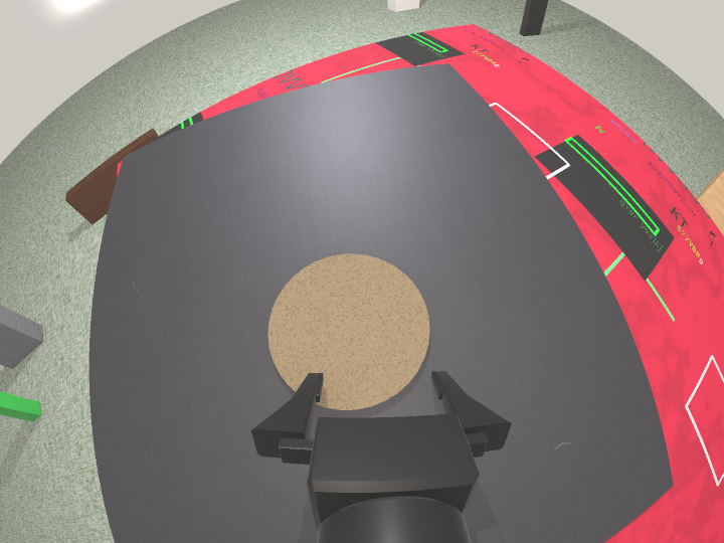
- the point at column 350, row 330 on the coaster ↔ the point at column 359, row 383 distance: 3.2 cm
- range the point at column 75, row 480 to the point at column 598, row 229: 170.4 cm
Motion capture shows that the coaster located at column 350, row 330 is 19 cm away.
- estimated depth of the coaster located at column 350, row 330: 19 cm
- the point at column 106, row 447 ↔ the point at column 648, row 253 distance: 47.5 cm
